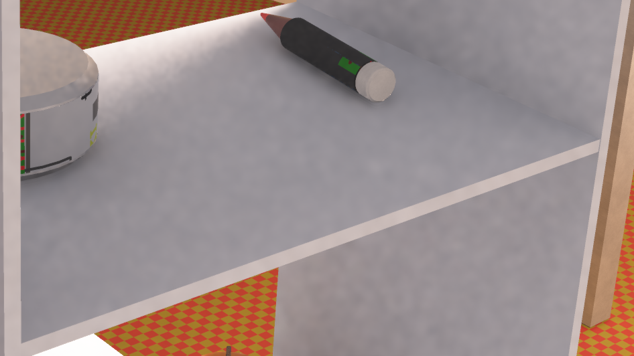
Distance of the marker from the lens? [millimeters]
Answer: The camera is 721 mm from the marker.
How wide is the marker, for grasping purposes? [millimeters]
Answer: It measures about 16 mm.
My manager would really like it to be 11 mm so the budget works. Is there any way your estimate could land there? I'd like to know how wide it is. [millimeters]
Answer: Close to 16 mm.
